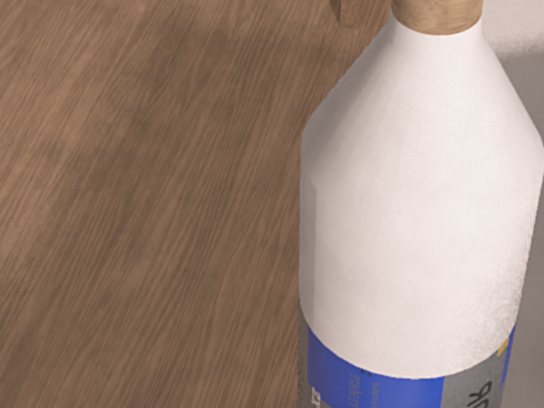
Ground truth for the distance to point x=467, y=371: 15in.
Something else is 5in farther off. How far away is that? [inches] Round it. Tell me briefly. That would be 20in.
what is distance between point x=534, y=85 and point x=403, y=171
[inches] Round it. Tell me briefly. 13in
